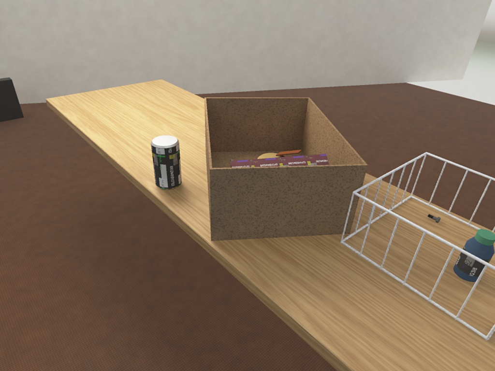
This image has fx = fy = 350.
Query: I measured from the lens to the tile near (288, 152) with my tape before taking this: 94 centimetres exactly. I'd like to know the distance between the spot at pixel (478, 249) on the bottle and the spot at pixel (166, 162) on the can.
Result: 65.9 centimetres.
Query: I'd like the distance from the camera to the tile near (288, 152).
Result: 94 centimetres.
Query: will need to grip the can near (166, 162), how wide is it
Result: 6.3 centimetres.
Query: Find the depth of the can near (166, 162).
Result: 82 centimetres.
